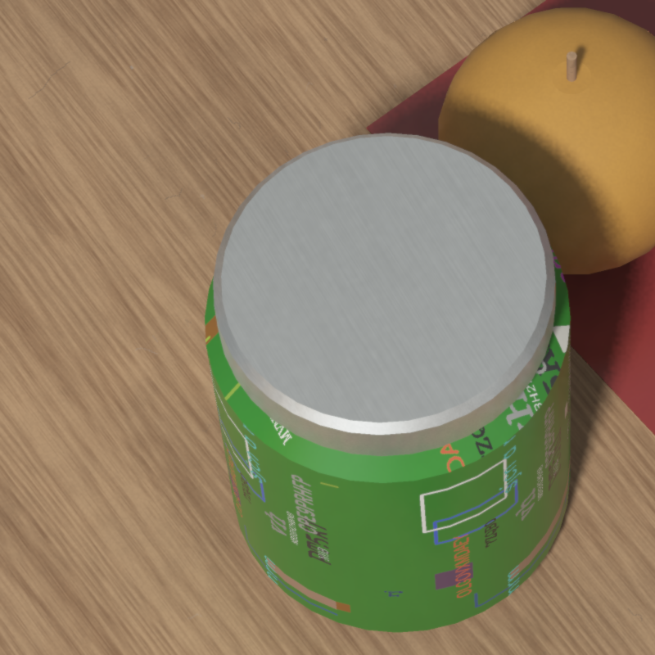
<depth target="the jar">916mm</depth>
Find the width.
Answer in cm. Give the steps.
Distance from the camera = 91.6 cm (given)
Endpoints: (215, 396), (569, 369)
Apparent span = sqrt((569 - 215)**2 + (396 - 369)**2) = 355 px
Focal length ~ 3970 px
Real span = distance from the camera * apparent span / focal length = 91.6 * 355 / 3970 = 8.2 cm
